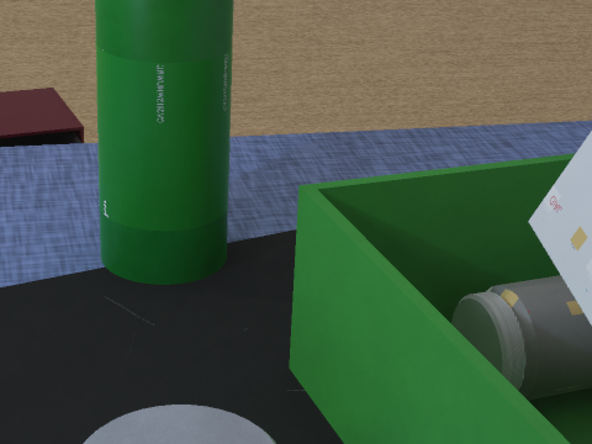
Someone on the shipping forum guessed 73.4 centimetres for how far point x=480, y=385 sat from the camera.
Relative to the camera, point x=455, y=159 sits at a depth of 107.5 centimetres.
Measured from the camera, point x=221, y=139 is 82.5 centimetres away.
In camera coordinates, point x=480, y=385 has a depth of 53.5 centimetres.
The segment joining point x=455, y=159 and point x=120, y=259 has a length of 35.2 centimetres.
